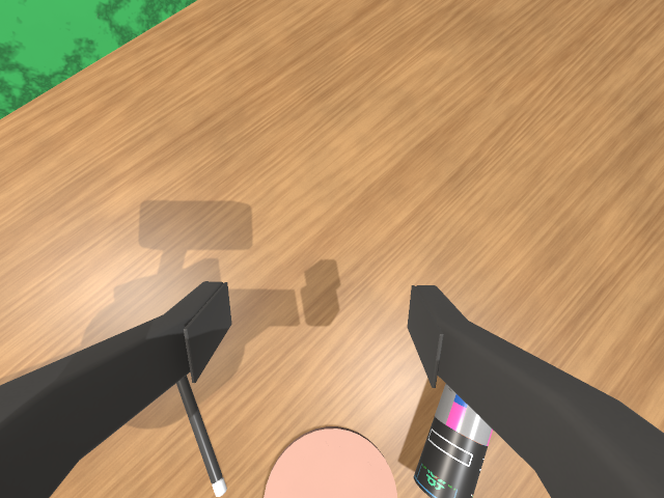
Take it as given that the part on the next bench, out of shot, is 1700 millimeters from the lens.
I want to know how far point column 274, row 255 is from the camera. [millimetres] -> approximately 222 millimeters
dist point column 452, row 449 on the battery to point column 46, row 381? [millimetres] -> approximately 194 millimeters
